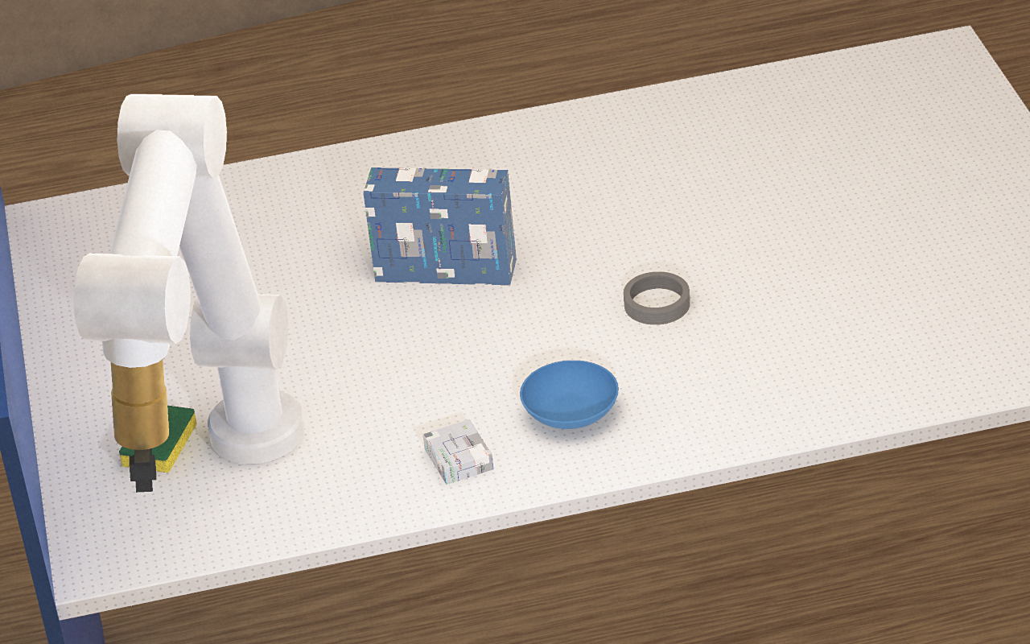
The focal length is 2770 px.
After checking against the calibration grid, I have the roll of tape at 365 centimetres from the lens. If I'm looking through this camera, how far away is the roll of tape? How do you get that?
Distance from the camera = 365.0 cm (from the question)
So the depth is 365.0 cm.
